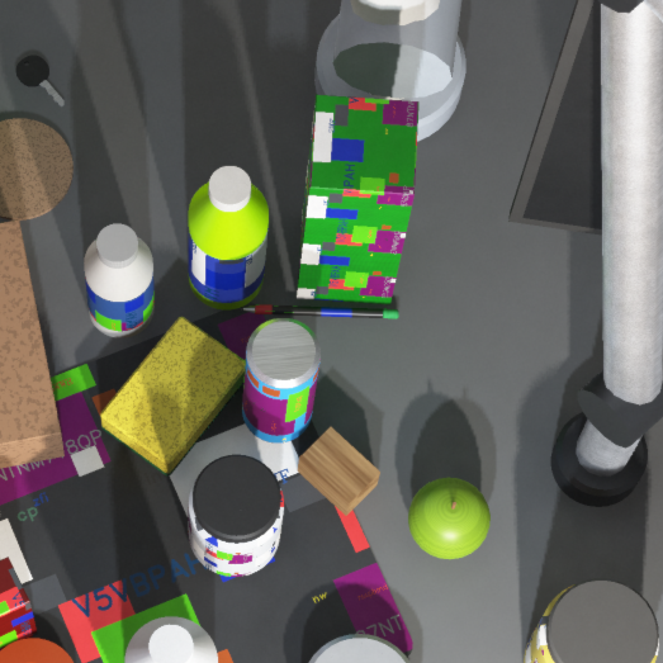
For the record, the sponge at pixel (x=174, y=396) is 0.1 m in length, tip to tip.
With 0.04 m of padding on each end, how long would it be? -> 0.18 m
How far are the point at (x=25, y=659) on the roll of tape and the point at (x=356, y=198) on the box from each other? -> About 0.39 m
